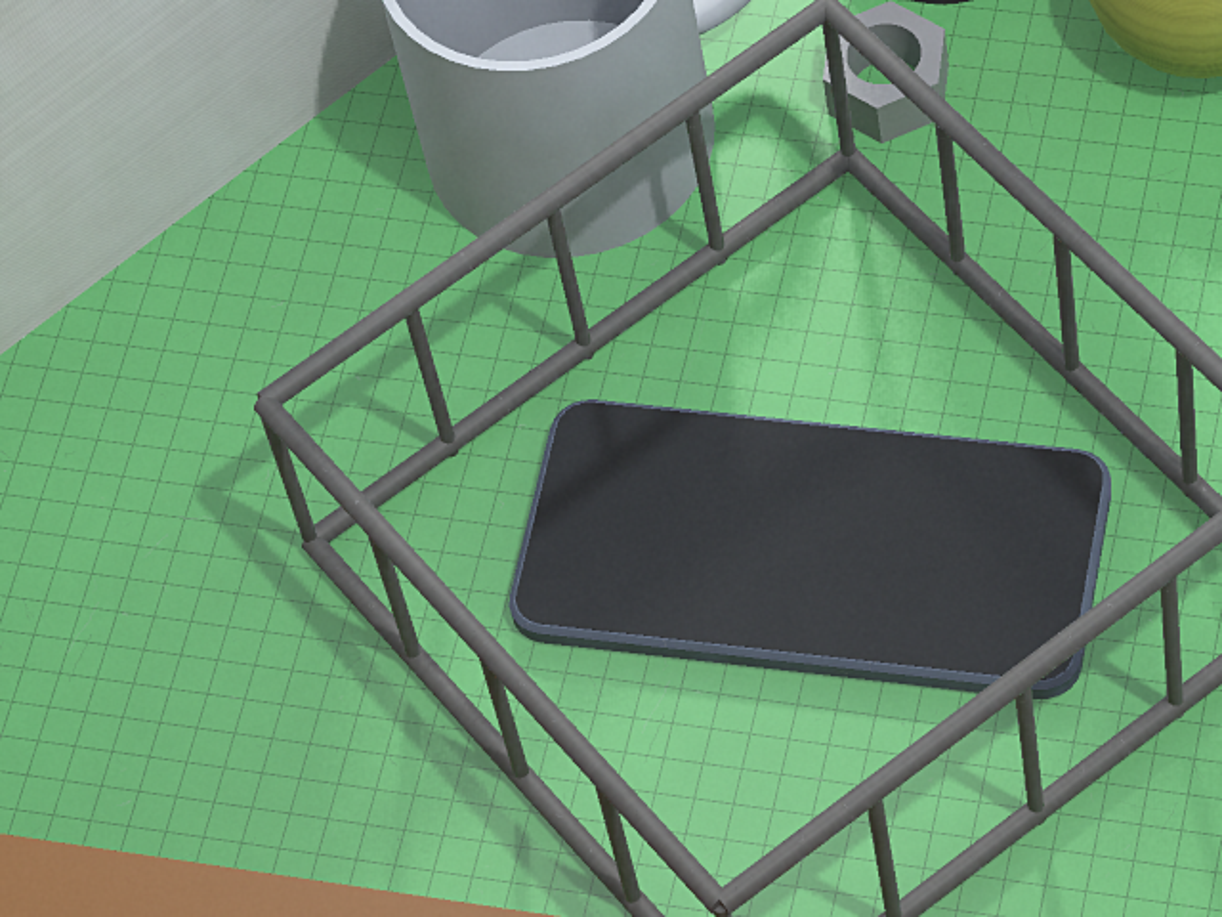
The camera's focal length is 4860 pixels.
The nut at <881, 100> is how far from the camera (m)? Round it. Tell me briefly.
1.3 meters, roughly.

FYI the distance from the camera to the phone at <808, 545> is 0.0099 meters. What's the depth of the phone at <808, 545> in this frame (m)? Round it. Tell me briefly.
0.0099 meters can't be right. It looks like about 1.3 meters.

